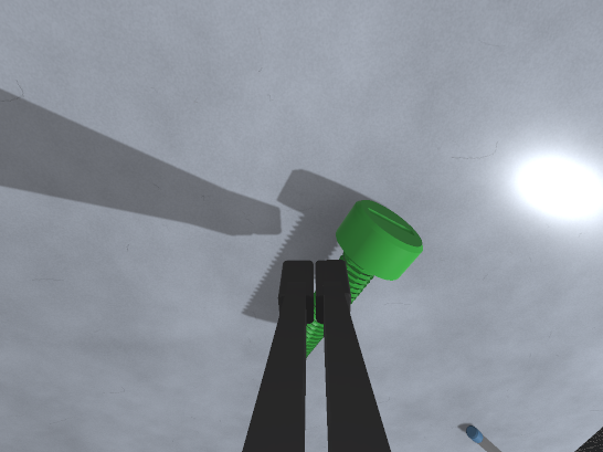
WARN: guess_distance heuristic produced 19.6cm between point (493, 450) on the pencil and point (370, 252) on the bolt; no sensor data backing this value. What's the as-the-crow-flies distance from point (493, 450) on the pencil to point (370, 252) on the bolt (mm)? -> 228
